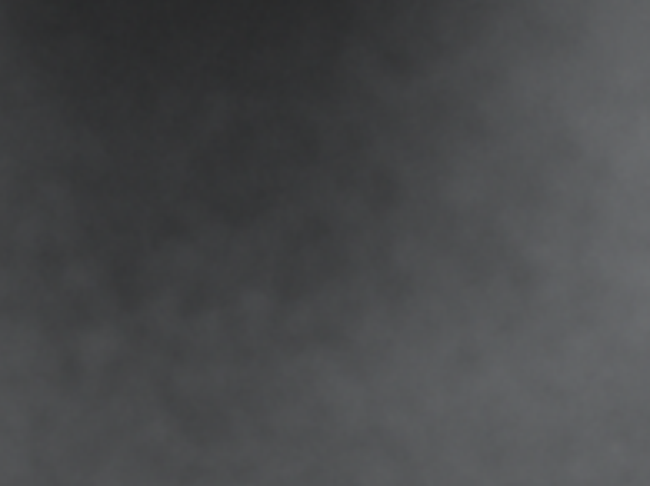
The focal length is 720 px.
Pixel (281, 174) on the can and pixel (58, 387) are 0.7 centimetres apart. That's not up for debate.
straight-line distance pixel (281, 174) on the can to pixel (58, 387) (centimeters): 0.7
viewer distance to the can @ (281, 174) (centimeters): 1.4
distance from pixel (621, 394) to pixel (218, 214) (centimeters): 1.1
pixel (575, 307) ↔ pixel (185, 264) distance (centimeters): 0.9
